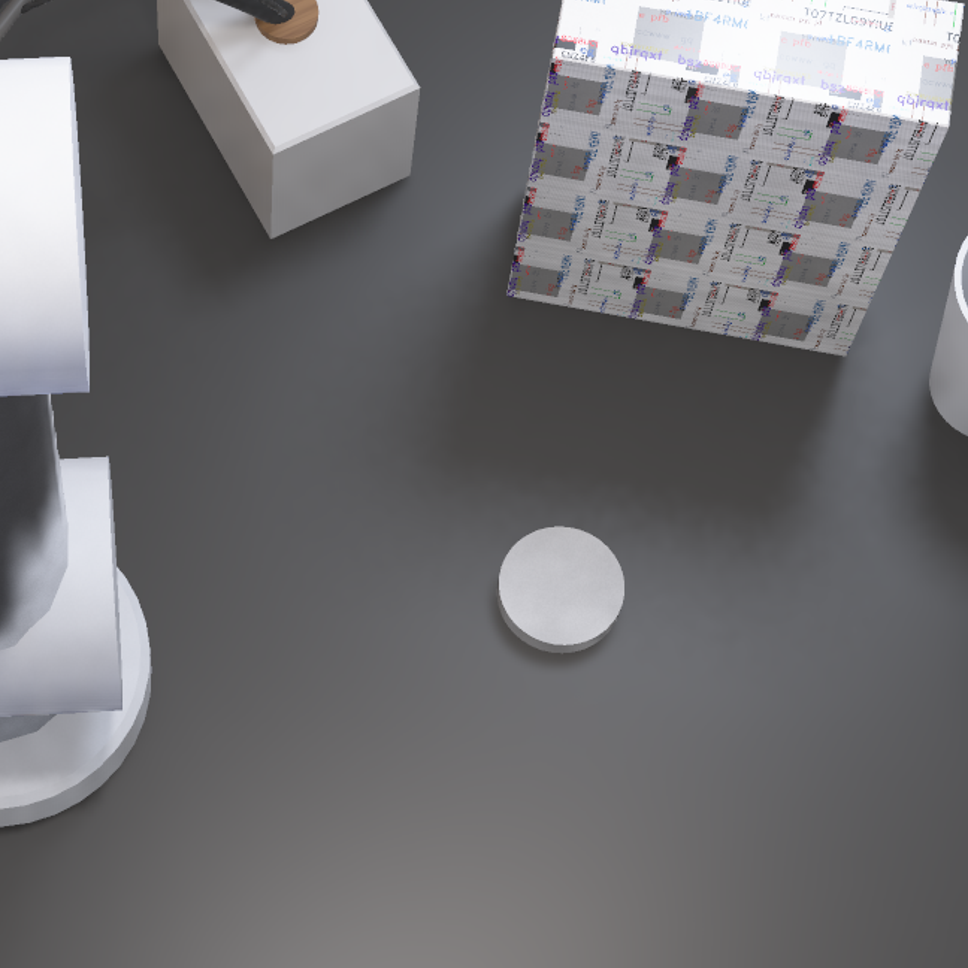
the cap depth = 1.37m.
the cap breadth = 0.06m.
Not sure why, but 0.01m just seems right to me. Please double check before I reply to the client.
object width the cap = 0.06m.
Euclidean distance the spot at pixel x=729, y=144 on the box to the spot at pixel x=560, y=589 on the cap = 0.22m.
